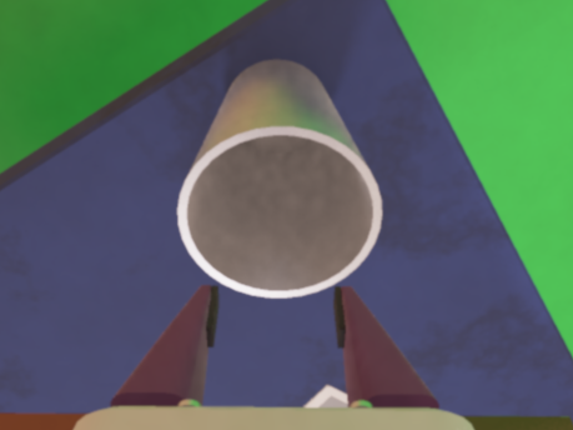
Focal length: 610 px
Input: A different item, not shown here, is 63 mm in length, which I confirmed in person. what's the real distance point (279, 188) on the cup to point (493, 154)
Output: about 1011 mm
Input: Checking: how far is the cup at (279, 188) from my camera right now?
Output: about 287 mm
